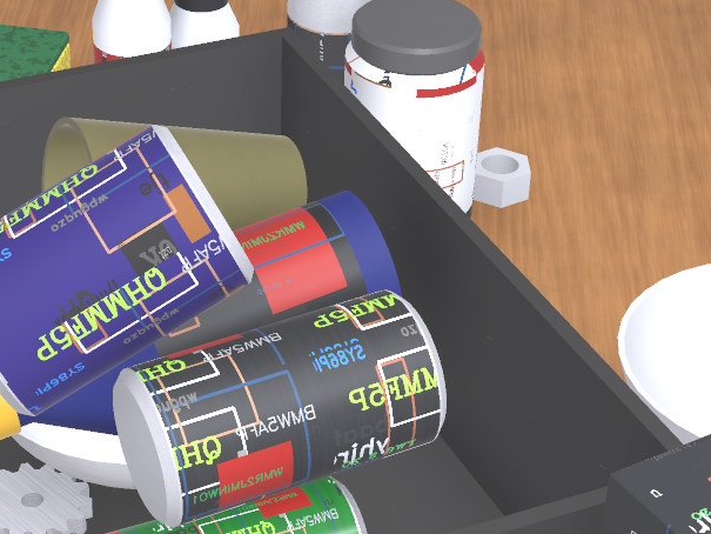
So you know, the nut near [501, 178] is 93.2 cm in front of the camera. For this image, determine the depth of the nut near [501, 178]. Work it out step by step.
Distance from the camera = 93.2 cm, as given
There's nothing to calculate: the depth is 93.2 cm.
